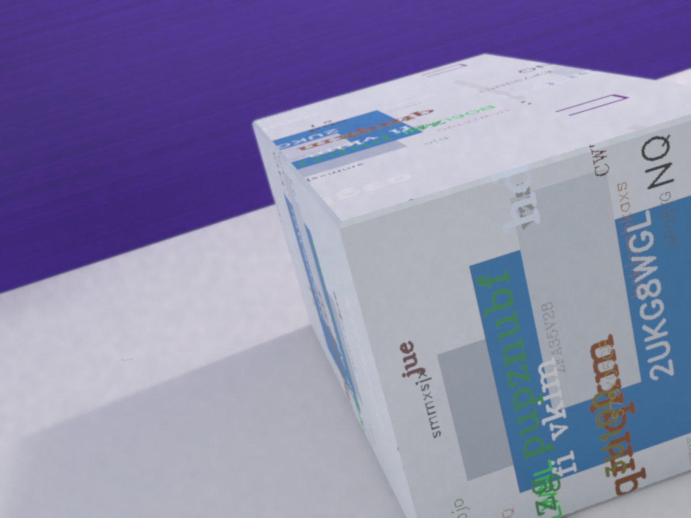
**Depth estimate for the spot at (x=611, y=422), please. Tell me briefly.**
Estimated at 156 millimeters.

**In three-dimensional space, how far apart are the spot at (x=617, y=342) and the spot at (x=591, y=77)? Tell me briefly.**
Just about 66 millimeters.

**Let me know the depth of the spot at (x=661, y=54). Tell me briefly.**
622 millimeters from the camera.

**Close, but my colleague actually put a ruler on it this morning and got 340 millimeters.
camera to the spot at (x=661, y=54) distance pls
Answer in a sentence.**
It's 340 millimeters away.

